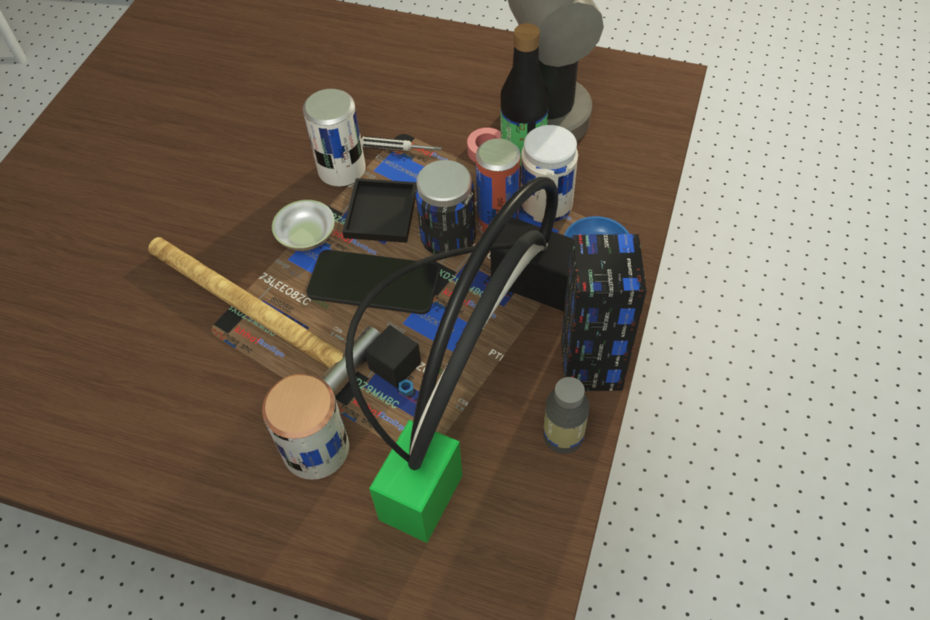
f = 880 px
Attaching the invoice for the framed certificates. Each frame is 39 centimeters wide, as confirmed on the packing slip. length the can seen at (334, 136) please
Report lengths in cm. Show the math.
Distance from the camera ≈ 115.5 cm
Opposite edges: (324, 89), (347, 184)
Size in the image = √((347 − 324)² + (184 − 89)²) = 98 px
Physical size = distance from the camera × size in the image / focal length = 115.5 × 98 / 880 = 12.9 cm
